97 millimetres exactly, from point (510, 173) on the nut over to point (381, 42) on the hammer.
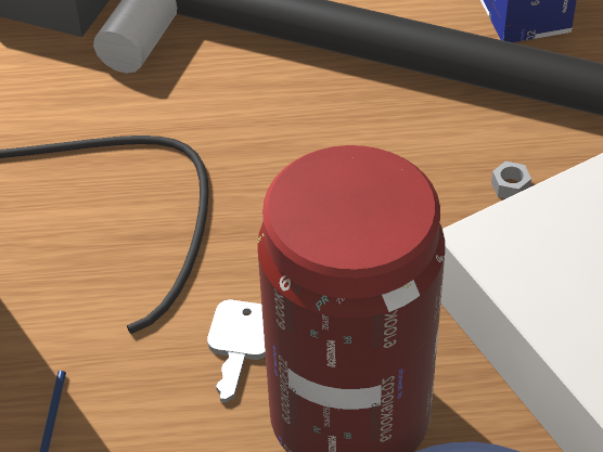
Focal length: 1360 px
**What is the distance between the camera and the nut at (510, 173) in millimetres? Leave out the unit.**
636

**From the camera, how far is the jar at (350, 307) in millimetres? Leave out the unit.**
450

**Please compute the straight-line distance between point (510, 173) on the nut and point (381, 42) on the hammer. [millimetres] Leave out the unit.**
97

